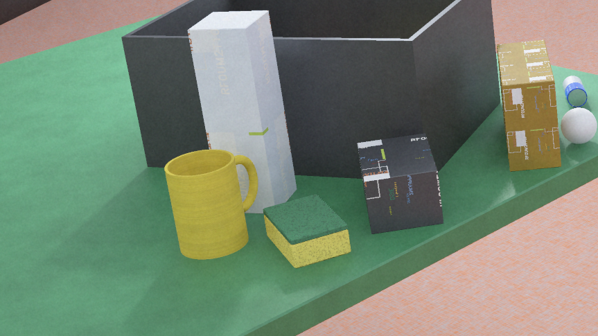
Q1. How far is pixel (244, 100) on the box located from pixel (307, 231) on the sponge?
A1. 0.18 m

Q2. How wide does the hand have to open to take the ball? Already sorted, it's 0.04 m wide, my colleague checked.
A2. 0.04 m

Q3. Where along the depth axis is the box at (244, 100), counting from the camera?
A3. 1.32 m

